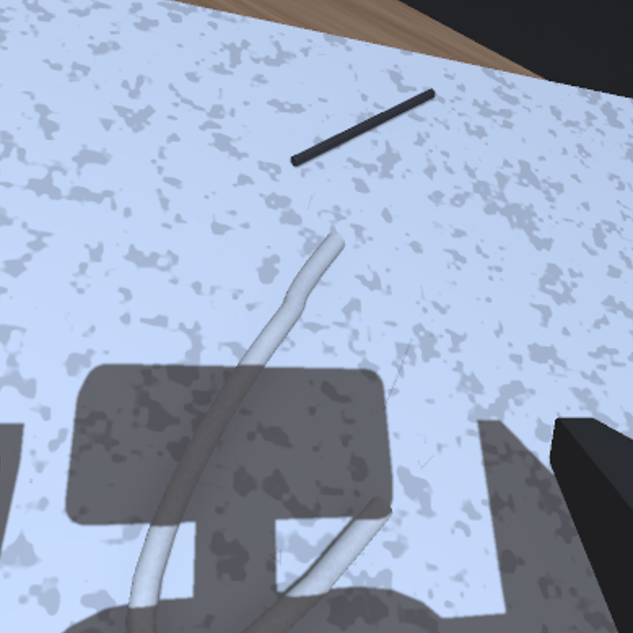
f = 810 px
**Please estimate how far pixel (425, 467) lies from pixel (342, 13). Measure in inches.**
I'd say 5.9 inches.

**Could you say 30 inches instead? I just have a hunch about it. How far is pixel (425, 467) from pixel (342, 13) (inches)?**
Somewhere around 5.9 inches.

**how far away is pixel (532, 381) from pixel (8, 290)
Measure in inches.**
It comes to 4.8 inches.

